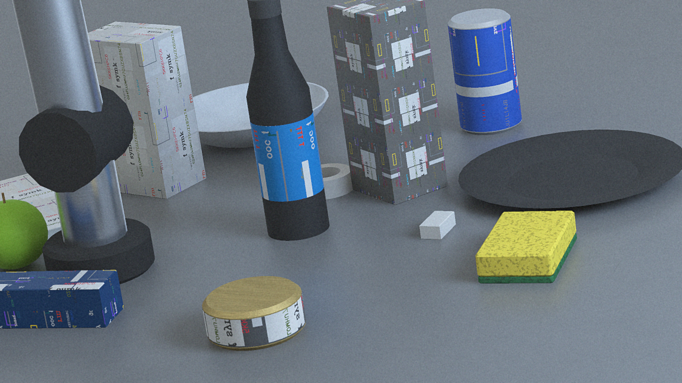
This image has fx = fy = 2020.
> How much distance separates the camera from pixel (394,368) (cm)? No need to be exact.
161 cm
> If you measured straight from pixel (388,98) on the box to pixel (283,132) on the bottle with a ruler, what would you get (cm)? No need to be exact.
12 cm
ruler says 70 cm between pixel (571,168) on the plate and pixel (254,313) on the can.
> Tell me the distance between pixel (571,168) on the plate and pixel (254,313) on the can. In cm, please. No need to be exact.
70 cm
